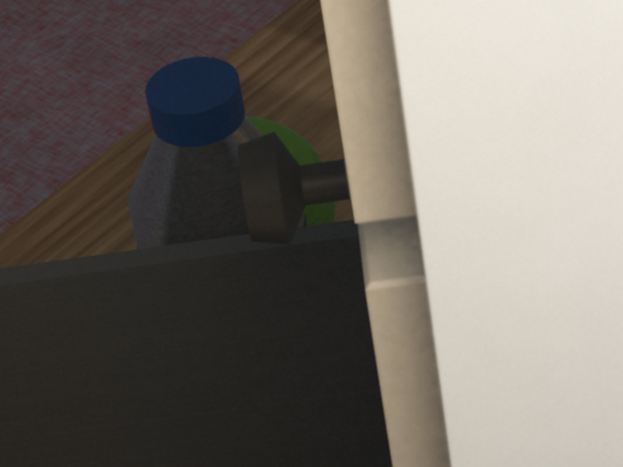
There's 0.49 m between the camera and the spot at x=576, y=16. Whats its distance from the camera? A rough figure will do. The stated value is 0.49 m.
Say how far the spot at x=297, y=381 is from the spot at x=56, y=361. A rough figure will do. It comes to 0.09 m.
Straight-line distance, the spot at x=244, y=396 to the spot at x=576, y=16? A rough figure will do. 0.47 m
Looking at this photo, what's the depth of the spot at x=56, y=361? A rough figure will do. 0.93 m from the camera.
